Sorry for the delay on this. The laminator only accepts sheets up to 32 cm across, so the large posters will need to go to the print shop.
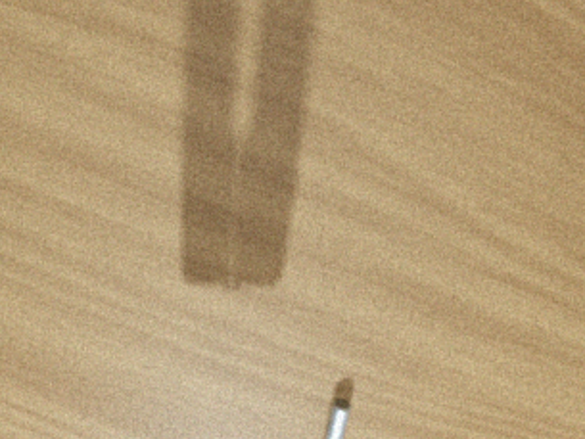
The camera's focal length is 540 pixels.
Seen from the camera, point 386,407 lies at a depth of 16.6 cm.
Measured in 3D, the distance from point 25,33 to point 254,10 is 5.6 cm.
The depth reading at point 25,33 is 11.4 cm.
